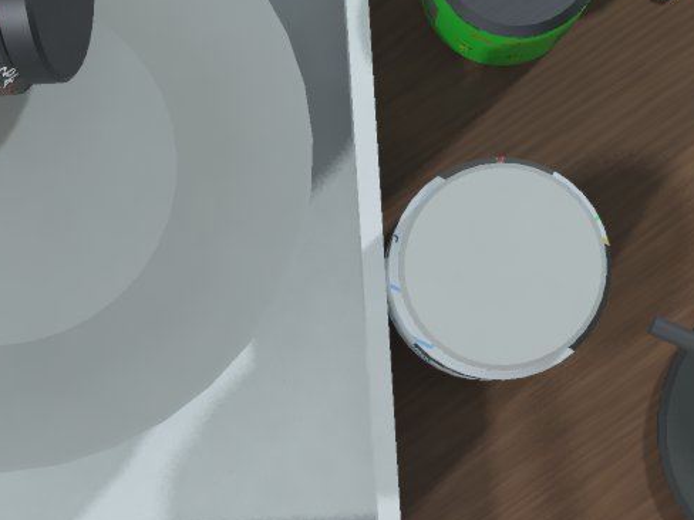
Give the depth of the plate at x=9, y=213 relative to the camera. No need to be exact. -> I'd estimate 1.4 m.
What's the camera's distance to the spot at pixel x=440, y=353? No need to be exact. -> About 1.3 m.
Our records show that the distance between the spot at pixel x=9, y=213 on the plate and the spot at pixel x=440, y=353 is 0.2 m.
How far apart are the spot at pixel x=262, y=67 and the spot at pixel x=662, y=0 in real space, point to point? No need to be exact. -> 0.2 m
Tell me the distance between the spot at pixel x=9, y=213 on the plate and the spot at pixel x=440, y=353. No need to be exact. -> It's 0.2 m.
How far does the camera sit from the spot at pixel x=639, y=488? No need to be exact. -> That's 1.5 m.
